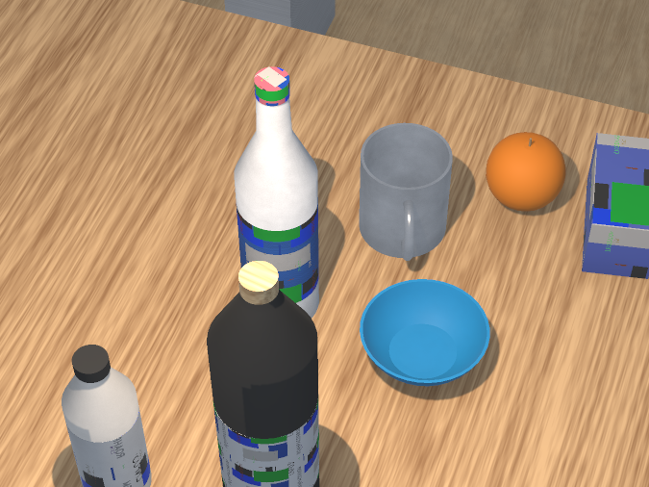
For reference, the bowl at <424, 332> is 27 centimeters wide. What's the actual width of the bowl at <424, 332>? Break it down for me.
Real size = 27.0 cm (your figure)
So the width is 27.0 cm.
